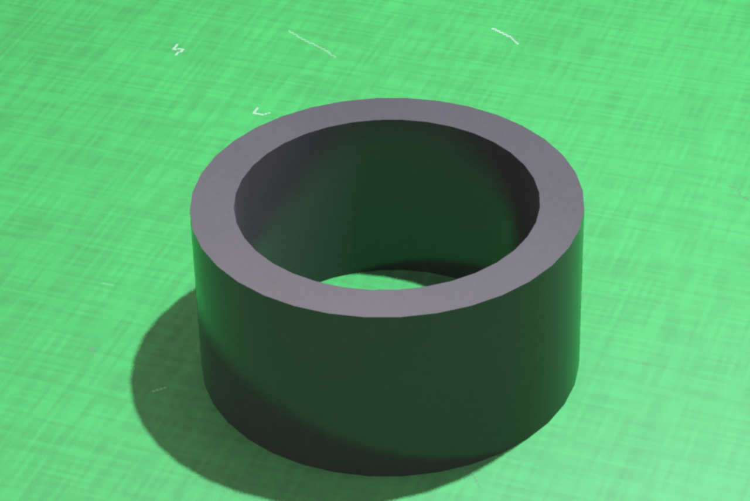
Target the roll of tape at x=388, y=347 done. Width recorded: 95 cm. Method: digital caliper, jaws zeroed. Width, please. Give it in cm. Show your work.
95 cm can't be right, so I'll go by the picture.
Distance ≈ 61.1 cm
Endpoints: (195, 287), (581, 287)
Size in the image = 581 − 195 = 386 px
Focal length ≈ 2470 px
Physical size = distance × size in the image / focal length = 61.1 × 386 / 2470 = 9.5 cm
